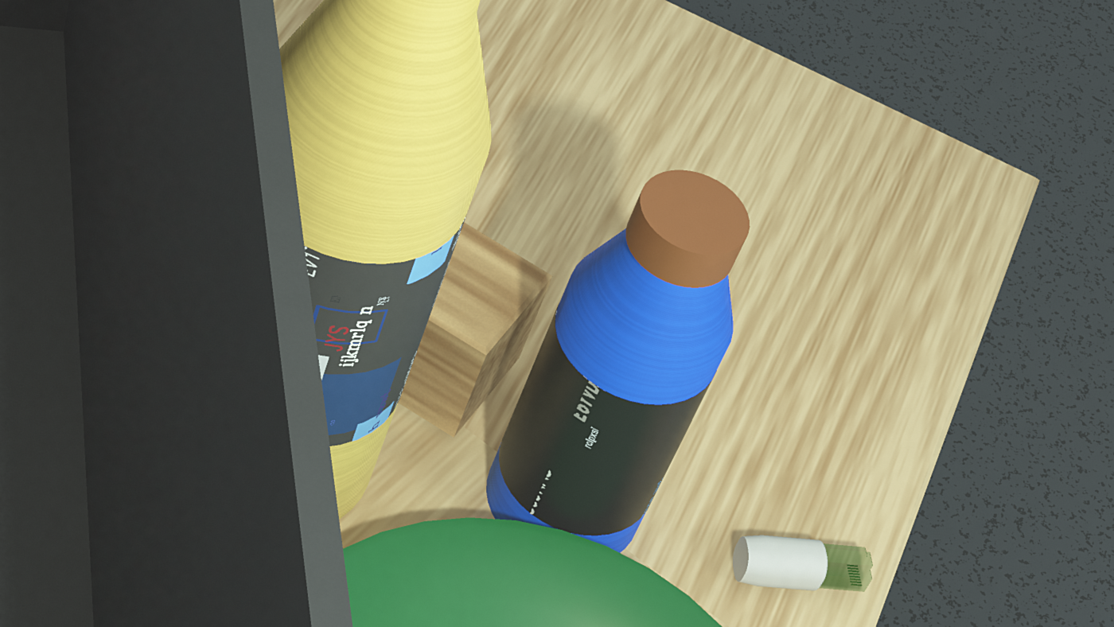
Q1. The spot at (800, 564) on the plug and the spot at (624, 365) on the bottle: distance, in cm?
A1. About 10.7 cm.

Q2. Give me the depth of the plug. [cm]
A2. About 74.7 cm.

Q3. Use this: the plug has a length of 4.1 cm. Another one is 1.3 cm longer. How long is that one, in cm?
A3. 5.4 cm.

